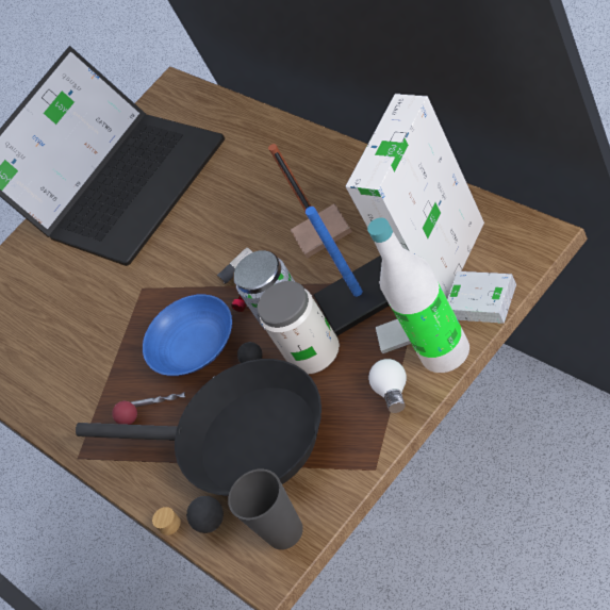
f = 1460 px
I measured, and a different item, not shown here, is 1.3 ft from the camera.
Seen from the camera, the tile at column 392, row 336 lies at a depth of 7.3 ft.
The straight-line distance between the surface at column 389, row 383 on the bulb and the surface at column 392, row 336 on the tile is 0.4 ft.
